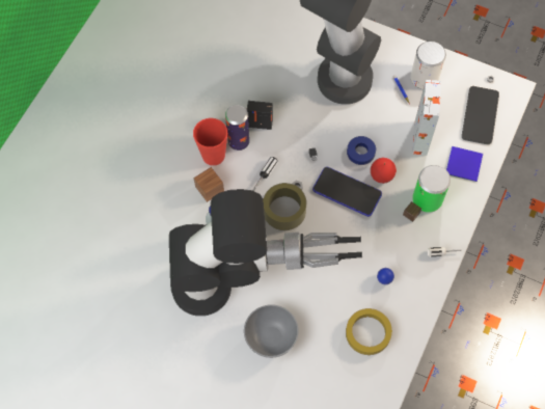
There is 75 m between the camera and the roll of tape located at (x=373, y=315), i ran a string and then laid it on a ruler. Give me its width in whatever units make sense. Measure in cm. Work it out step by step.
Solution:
75 m can't be right, so I'll go by the picture.
Distance ≈ 196.4 cm
Opposite edges: (346, 331), (391, 331)
Apparent span = 391 − 346 = 45 px
Focal length ≈ 880 px
True span = distance × apparent span ÷ focal length = 196.4 × 45 ÷ 880 = 10.0 cm
